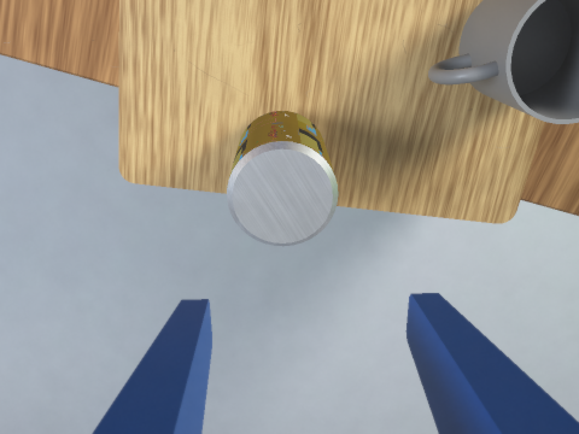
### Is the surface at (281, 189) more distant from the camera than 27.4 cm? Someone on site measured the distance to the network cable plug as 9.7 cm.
yes

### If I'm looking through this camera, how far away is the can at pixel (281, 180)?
34 cm

